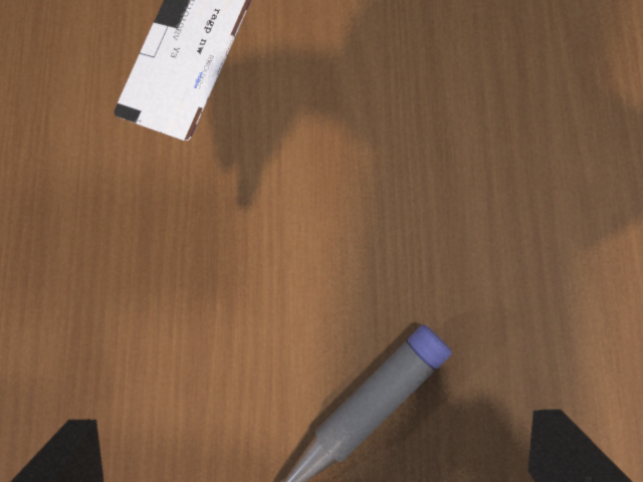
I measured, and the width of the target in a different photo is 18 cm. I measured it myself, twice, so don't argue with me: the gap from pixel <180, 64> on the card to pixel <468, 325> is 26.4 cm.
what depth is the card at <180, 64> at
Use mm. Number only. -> 364
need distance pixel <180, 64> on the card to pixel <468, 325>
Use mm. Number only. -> 264
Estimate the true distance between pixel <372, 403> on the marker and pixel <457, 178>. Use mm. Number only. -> 130
